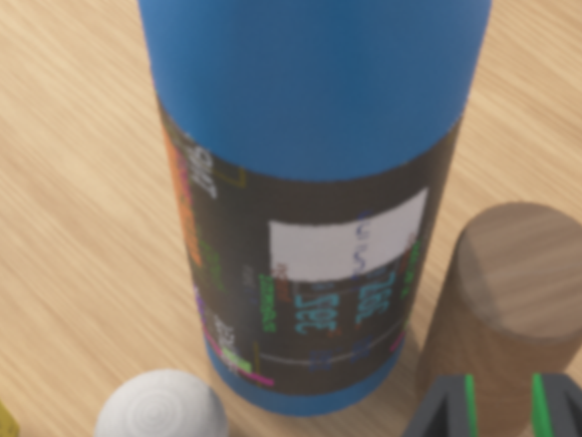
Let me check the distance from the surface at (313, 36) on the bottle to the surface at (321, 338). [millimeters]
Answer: 87 millimetres
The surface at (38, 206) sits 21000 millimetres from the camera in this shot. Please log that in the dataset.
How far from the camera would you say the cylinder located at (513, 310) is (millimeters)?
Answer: 163 millimetres
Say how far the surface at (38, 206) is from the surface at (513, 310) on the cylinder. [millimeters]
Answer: 155 millimetres
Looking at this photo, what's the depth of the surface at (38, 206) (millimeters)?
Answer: About 259 millimetres, going by the photo. Is 21000 millimetres a typo?
